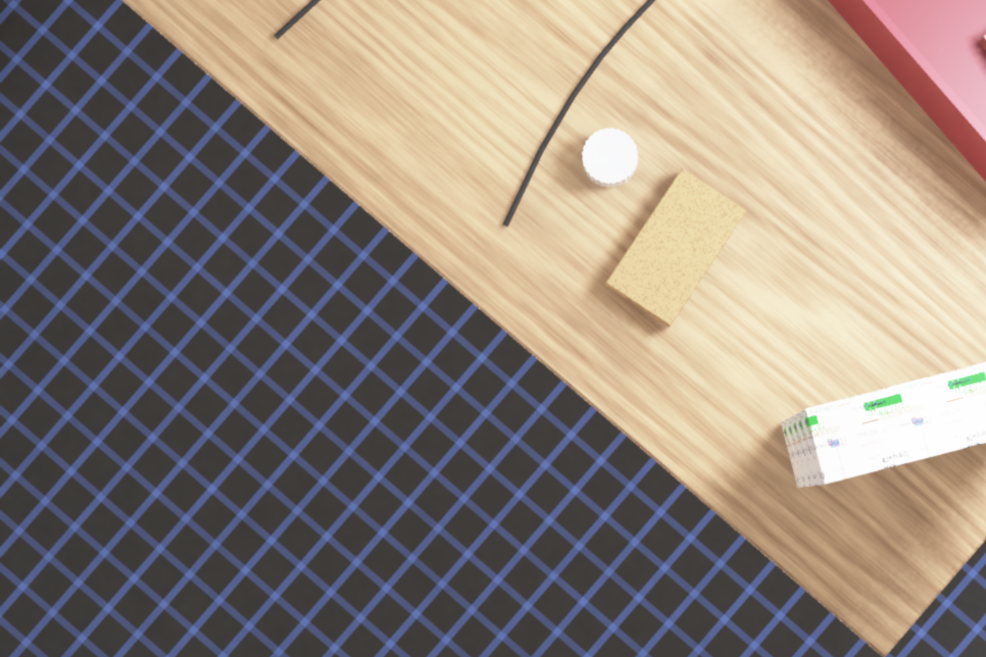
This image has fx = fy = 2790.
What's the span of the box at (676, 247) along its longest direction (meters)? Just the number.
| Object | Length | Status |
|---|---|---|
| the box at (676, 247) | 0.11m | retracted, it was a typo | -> 0.12
